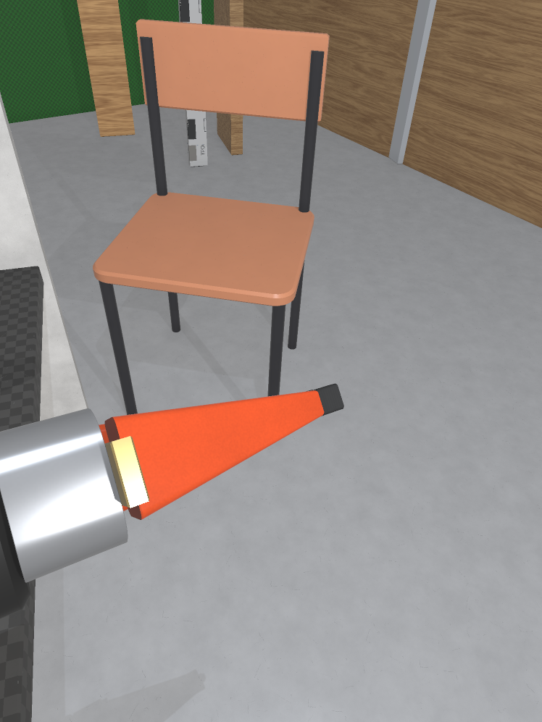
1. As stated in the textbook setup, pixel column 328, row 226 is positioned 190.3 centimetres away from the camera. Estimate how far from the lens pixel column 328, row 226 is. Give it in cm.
Depth: 190.3 centimetres.
